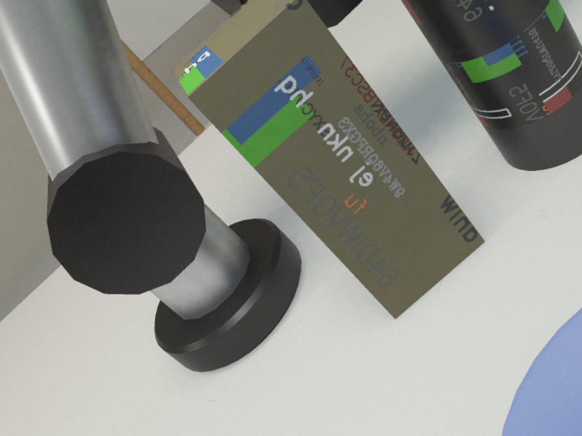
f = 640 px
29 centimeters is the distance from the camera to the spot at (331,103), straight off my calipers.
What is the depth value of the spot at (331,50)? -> 28 centimeters
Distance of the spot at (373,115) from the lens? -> 30 centimeters
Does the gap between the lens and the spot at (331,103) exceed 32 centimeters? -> no
